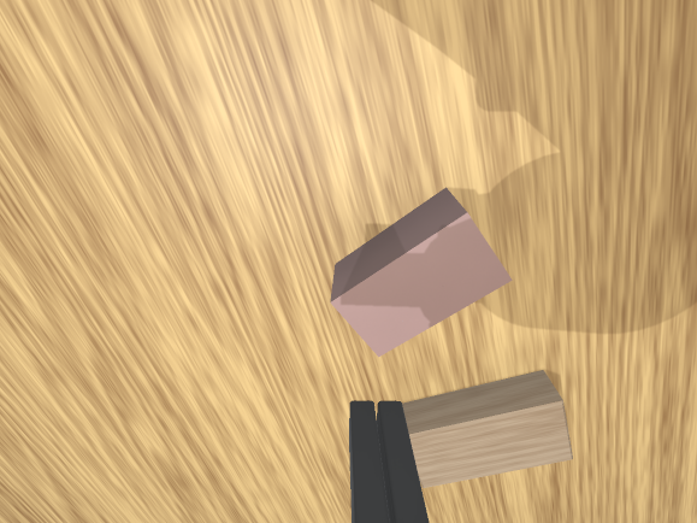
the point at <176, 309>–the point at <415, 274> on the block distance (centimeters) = 14.8
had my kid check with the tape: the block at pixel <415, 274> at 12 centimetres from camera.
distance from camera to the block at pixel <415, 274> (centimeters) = 12
